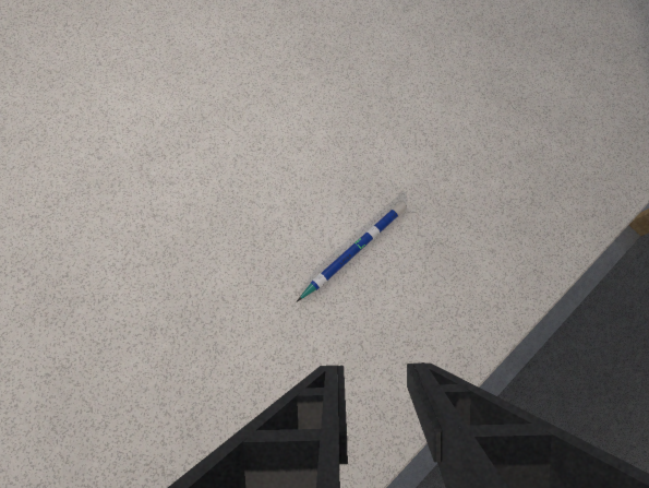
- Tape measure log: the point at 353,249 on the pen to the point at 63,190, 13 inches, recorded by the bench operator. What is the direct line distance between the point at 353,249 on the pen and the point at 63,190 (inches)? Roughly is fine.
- Based on your figure, 13 inches.
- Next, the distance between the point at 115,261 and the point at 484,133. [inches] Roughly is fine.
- It comes to 19 inches.
